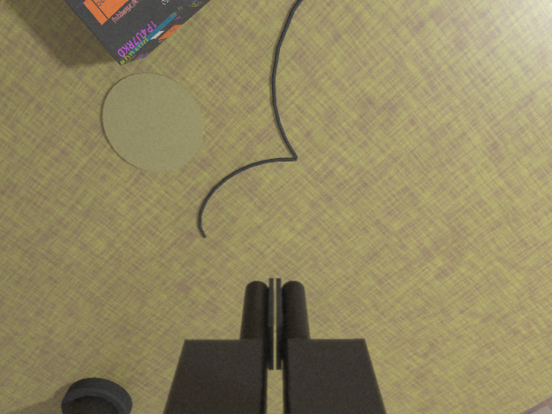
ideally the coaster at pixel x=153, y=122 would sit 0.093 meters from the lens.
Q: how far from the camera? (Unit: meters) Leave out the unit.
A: 0.409
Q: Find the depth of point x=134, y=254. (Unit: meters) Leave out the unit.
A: 0.477
